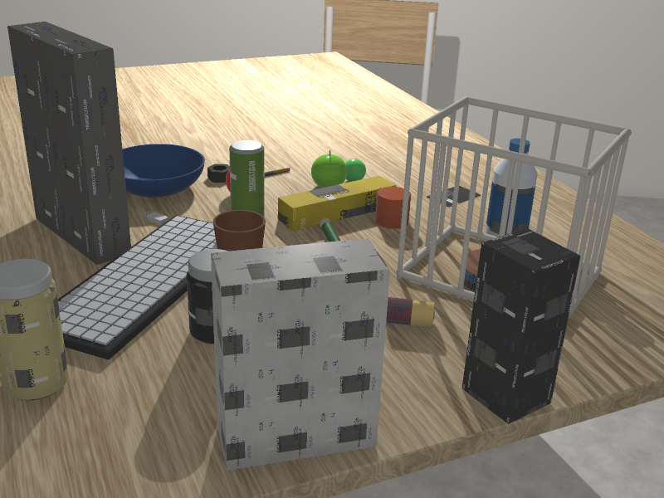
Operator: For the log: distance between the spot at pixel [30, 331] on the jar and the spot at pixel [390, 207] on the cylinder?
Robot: 24.3 inches.
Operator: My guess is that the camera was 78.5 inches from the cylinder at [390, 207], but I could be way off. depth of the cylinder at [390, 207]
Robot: 50.4 inches.
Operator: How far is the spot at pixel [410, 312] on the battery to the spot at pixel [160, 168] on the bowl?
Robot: 24.9 inches.
